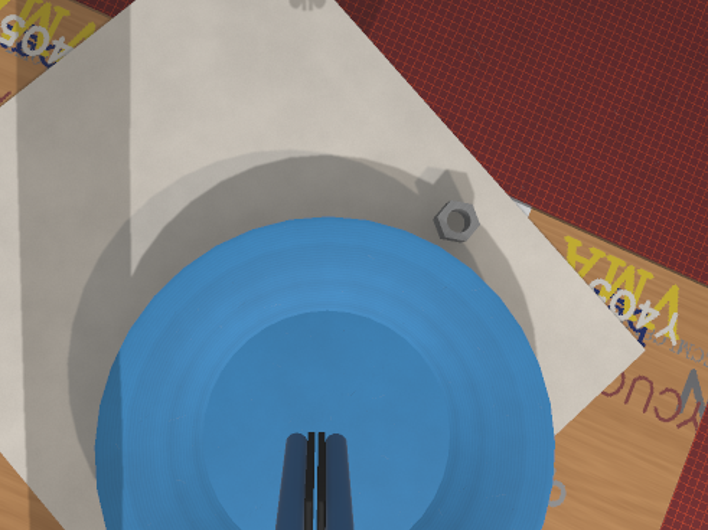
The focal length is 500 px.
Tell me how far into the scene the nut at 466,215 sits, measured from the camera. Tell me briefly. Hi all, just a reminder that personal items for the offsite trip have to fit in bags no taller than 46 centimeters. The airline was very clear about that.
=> Depth: 26.1 centimeters.
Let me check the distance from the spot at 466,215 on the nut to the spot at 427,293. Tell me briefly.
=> About 4.6 centimeters, straight-line.
